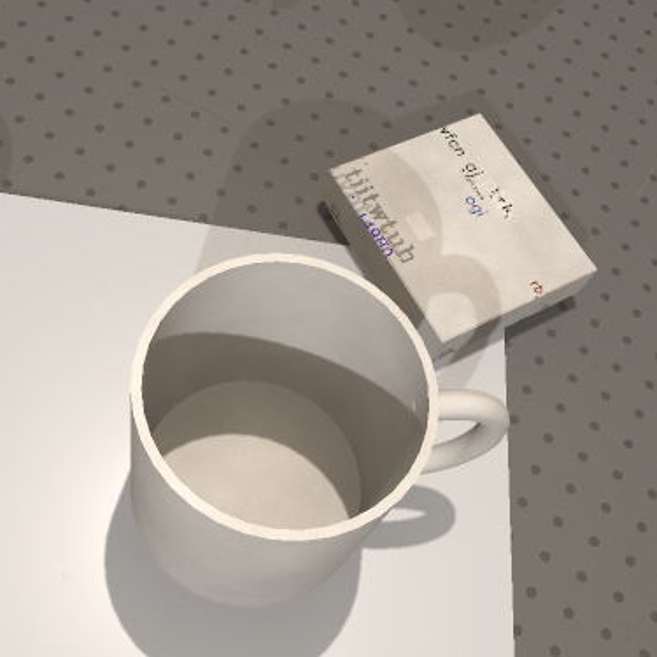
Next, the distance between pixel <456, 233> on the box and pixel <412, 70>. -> ~11.6 centimetres
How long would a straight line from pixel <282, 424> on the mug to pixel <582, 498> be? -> ~12.7 centimetres
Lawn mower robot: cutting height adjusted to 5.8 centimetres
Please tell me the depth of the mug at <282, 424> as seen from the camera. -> ~36.3 centimetres
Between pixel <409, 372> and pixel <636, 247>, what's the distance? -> ~20.2 centimetres
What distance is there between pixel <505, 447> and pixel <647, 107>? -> ~21.7 centimetres
